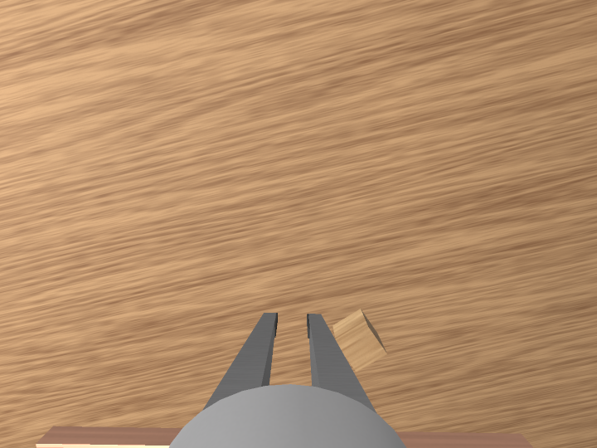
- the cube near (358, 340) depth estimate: 17 centimetres
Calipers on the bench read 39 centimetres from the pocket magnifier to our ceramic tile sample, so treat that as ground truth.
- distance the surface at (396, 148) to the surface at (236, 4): 12 centimetres
